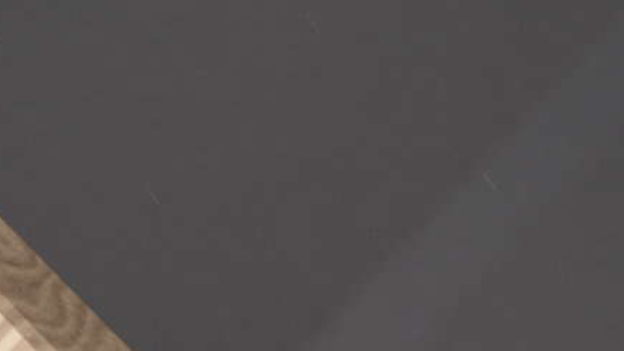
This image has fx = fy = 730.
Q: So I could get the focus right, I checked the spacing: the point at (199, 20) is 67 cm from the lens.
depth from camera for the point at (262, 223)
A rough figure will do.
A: The camera is 65 cm from the point at (262, 223).
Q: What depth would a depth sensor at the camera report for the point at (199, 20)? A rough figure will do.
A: Based on your figure, 67 cm.
